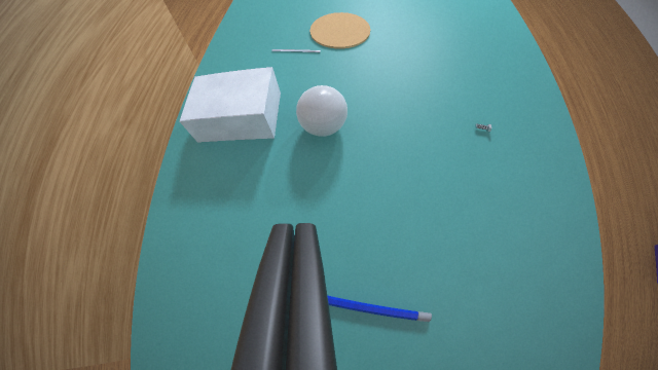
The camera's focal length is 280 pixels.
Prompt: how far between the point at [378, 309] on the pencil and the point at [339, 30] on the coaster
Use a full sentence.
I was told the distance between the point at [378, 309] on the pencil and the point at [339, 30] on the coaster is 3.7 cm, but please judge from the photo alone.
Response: The point at [378, 309] on the pencil and the point at [339, 30] on the coaster are 38.8 cm apart.

